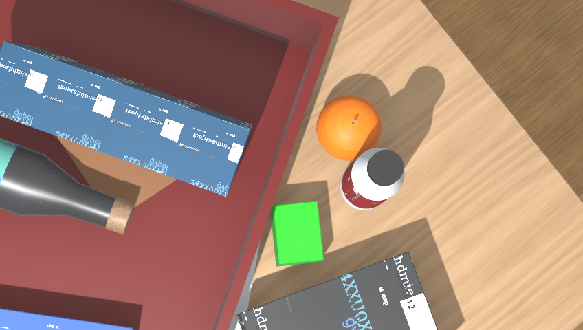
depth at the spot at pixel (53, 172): 128.1 centimetres.
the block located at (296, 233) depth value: 130.3 centimetres.
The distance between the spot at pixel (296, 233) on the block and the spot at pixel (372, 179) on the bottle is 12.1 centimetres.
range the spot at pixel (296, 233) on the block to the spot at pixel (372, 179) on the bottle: 12.1 centimetres.
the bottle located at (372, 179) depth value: 121.6 centimetres.
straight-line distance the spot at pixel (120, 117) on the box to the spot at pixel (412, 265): 30 centimetres.
